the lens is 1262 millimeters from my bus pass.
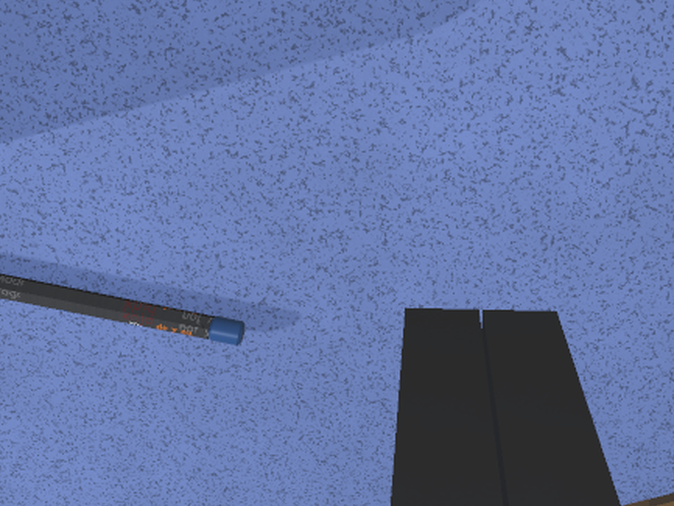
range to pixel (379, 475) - 310 millimeters
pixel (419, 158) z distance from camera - 232 millimeters
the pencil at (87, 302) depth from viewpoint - 270 millimeters
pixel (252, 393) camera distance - 294 millimeters
